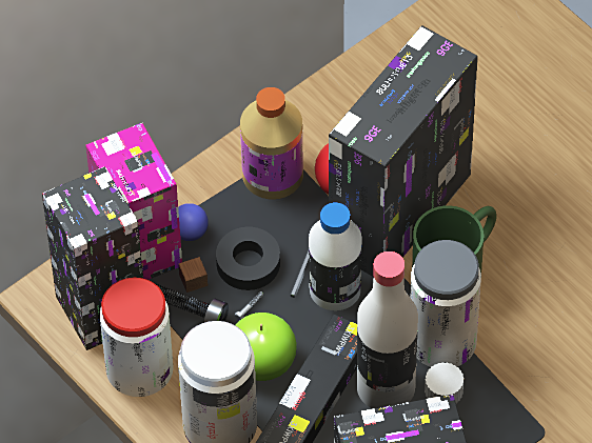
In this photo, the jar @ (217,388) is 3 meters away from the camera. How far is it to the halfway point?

That would be 1.5 meters.

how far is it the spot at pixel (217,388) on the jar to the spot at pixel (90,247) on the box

It comes to 0.18 meters.

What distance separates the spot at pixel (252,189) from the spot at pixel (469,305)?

Straight line: 0.31 meters.

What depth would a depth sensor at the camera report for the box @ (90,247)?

That's 3.03 meters.

